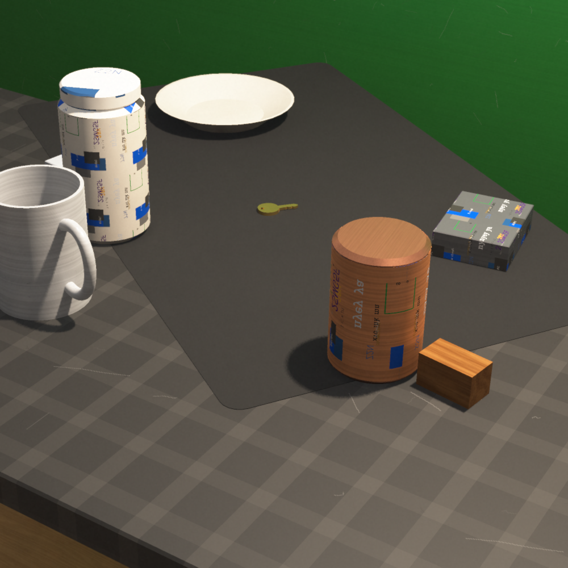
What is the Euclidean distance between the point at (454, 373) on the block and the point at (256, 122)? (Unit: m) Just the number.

0.506

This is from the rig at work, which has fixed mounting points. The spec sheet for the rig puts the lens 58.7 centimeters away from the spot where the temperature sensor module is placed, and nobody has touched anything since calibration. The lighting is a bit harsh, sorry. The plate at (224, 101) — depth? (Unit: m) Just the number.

1.39

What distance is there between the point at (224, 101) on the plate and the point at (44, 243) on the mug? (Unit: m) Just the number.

0.496

